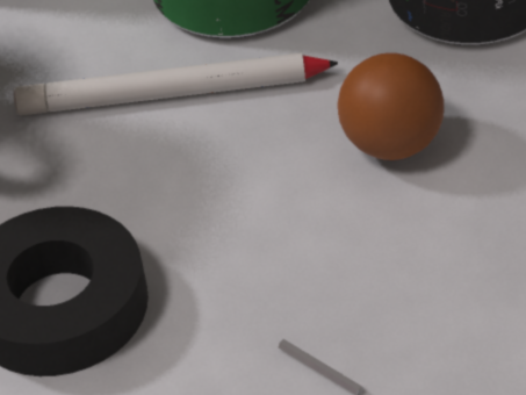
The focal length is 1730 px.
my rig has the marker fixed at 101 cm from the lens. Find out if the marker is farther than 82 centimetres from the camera yes
